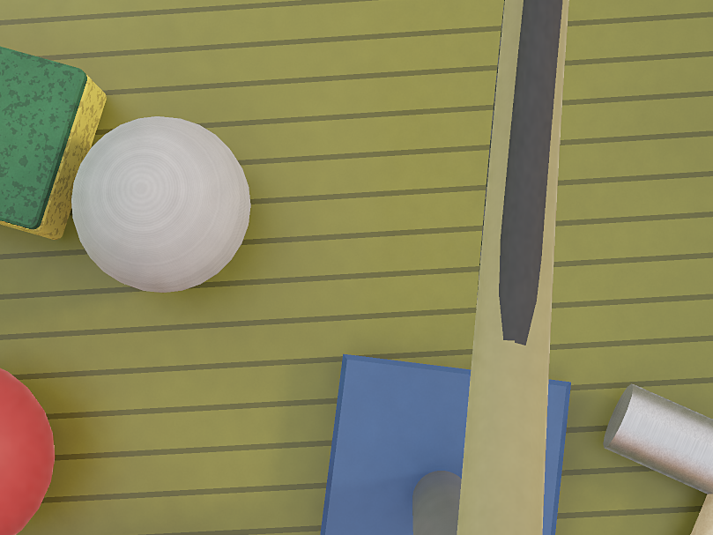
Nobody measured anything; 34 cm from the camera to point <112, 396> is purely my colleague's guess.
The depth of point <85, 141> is 45.1 cm.
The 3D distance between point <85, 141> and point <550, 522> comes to 23.8 cm.
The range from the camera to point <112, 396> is 44.9 cm.
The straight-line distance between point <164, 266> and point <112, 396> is 7.7 cm.
